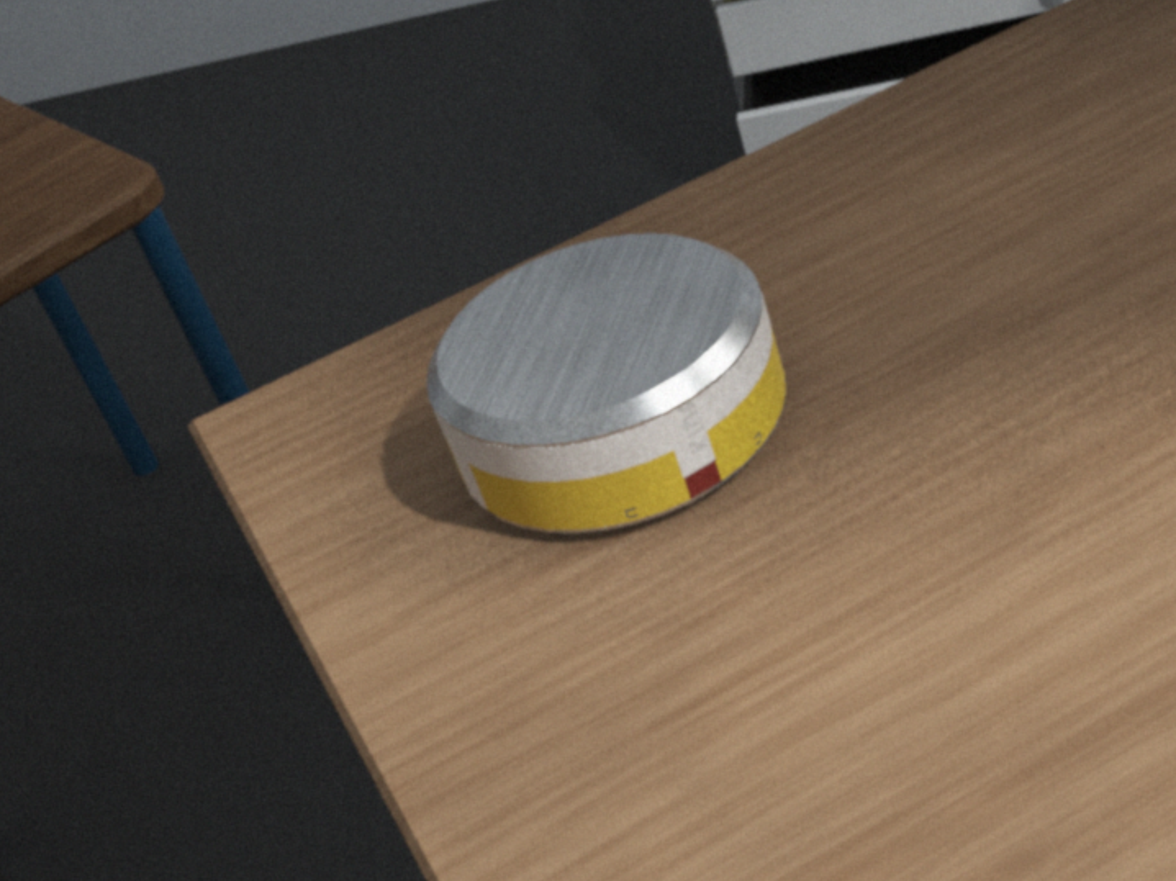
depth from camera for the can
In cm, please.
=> 44.7
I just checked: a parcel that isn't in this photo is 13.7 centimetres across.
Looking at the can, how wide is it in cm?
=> 8.1
